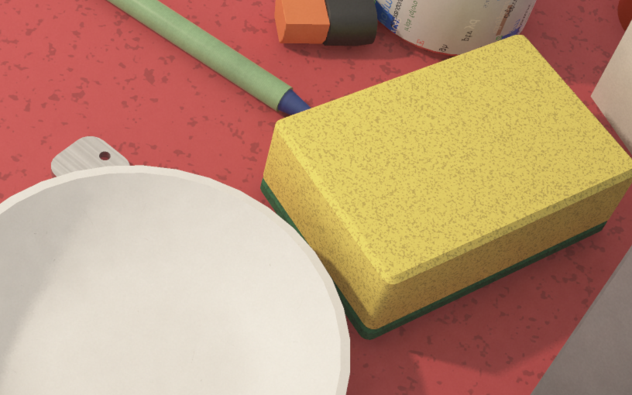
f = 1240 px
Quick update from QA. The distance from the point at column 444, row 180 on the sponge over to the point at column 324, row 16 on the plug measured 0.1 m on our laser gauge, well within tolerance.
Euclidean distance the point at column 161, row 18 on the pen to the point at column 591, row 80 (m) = 0.176
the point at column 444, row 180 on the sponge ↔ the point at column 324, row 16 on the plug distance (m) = 0.1
